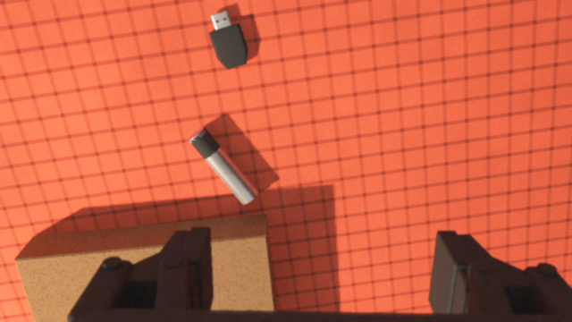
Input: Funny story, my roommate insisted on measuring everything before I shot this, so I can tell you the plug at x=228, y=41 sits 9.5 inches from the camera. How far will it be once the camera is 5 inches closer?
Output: That comes to 4.5 inches.
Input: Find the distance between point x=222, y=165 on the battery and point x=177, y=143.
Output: It comes to 1.1 inches.
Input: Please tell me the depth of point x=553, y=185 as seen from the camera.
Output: The camera is 11 inches from point x=553, y=185.
